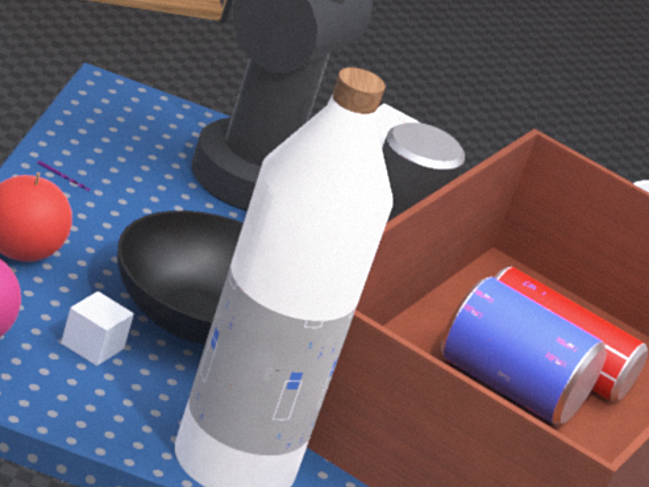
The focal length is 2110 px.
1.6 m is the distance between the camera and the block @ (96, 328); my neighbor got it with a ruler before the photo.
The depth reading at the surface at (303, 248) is 1.41 m.
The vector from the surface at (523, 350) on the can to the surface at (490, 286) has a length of 0.07 m.
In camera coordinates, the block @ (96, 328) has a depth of 1.6 m.
